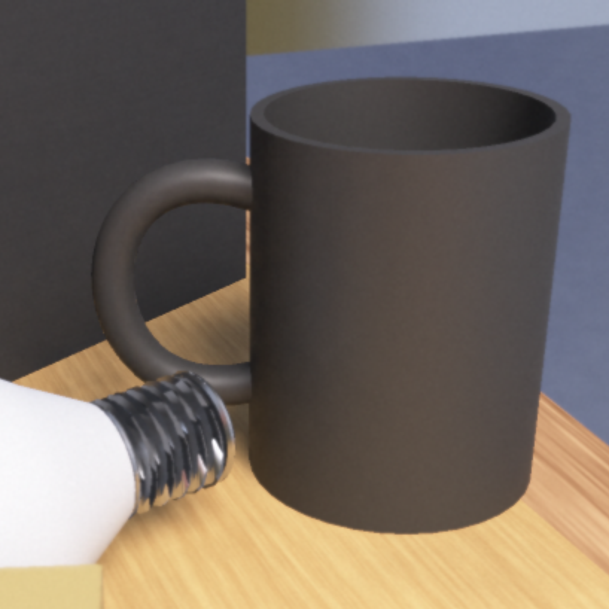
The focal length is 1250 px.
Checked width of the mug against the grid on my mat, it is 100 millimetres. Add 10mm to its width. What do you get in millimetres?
110mm.
